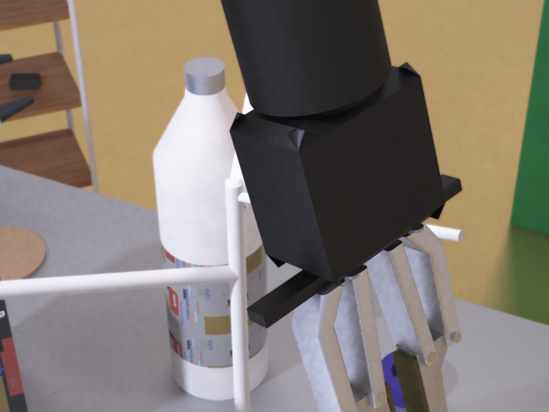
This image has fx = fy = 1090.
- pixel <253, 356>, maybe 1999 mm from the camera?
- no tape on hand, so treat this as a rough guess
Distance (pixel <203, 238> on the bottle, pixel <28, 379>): 249 mm
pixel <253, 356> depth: 951 mm
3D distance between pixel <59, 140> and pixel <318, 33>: 2027 mm
